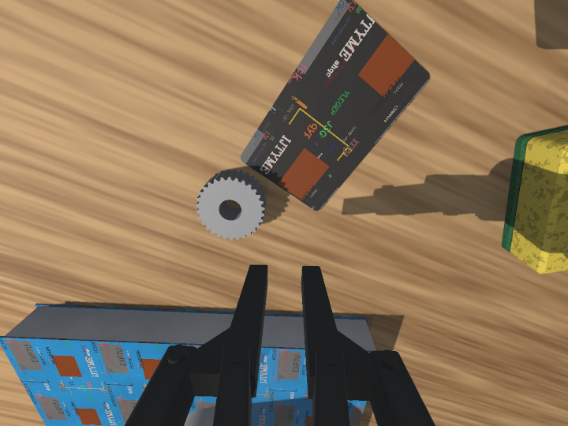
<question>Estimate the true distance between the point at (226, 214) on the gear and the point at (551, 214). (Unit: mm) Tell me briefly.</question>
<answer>Around 158 millimetres.</answer>
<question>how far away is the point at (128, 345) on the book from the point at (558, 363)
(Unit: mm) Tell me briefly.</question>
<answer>Roughly 316 millimetres.</answer>
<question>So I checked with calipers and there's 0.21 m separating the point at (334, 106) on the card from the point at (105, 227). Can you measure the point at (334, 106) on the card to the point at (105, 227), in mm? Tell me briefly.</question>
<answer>It comes to 210 millimetres.</answer>
